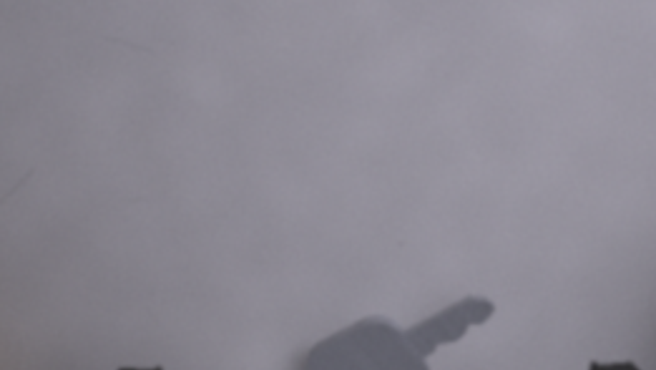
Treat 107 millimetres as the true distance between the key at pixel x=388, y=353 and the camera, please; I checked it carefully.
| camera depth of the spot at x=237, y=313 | 108 millimetres. |
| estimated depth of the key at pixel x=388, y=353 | 107 millimetres. |
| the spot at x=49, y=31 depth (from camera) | 88 millimetres. |
